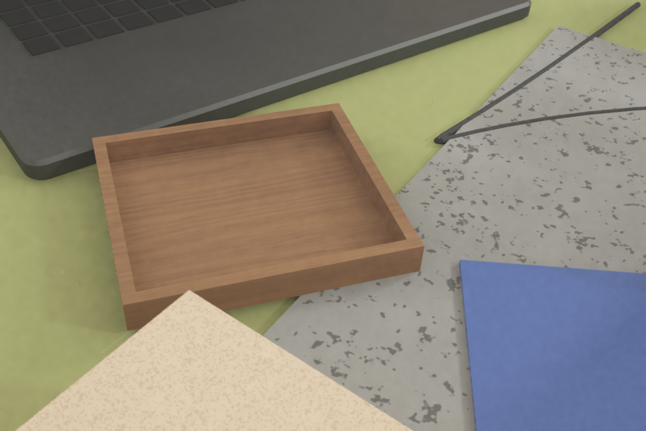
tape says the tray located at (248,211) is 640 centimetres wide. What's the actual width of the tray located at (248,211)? That 640 centimetres doesn't fit this picture. I'd estimate 12 centimetres.
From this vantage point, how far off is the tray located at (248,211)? 36 centimetres or so.
